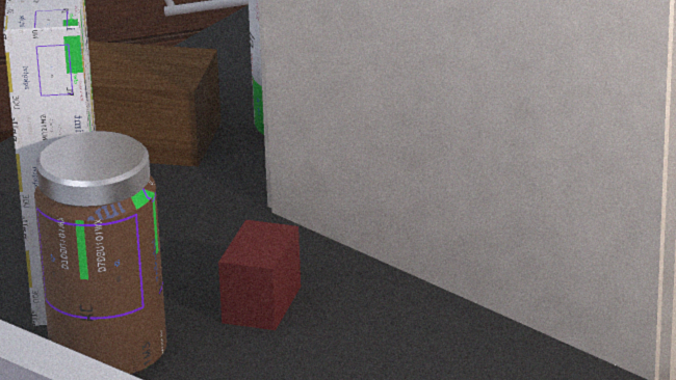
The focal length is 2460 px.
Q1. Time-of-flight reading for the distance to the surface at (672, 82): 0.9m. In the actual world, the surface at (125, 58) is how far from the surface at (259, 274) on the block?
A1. Straight line: 0.186m.

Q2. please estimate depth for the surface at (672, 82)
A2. That's given as 0.9m.

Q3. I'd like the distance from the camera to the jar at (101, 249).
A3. 0.942m.

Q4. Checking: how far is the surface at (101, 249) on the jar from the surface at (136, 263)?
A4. It comes to 0.017m.

